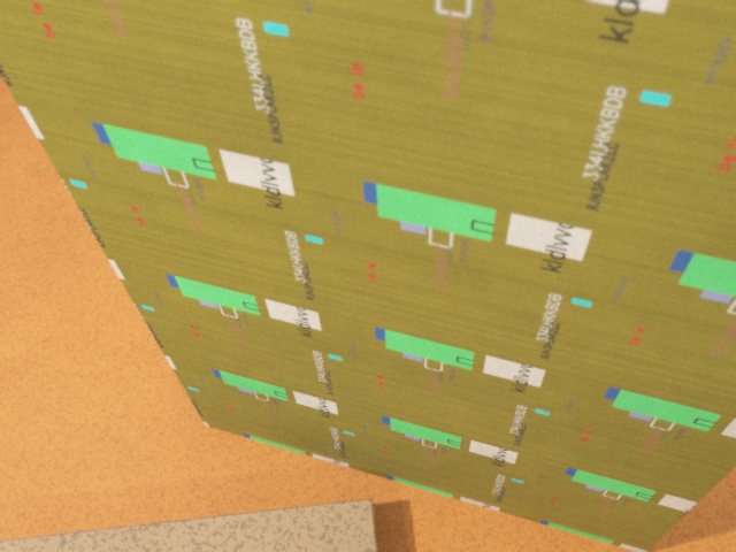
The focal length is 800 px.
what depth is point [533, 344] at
21.7 centimetres
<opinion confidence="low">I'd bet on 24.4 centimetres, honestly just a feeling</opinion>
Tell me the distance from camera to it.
21.7 centimetres
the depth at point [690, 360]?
20 centimetres
